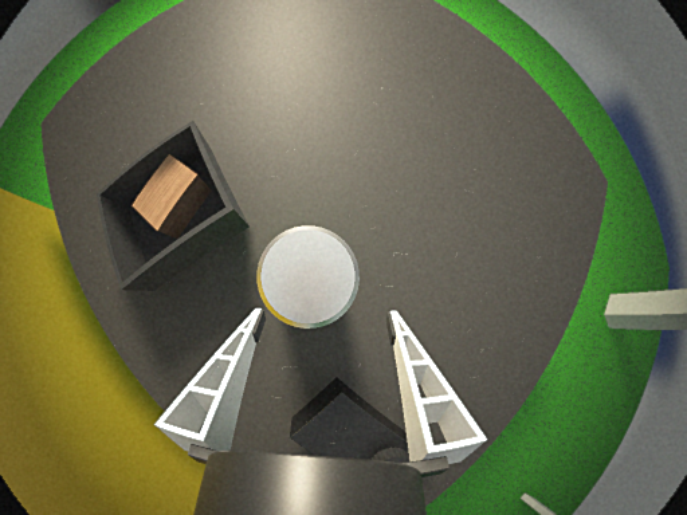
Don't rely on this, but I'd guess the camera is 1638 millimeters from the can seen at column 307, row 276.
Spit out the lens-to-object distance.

173 millimeters

